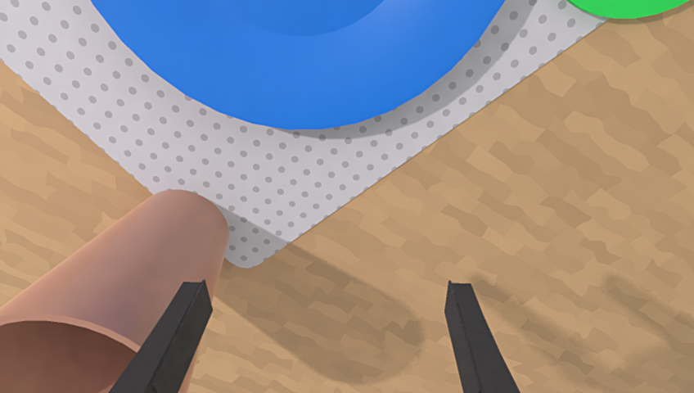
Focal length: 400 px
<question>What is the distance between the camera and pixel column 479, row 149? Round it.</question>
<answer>About 9 in.</answer>
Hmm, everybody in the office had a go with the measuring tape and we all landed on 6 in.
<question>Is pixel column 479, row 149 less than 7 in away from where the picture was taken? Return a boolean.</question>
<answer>True</answer>
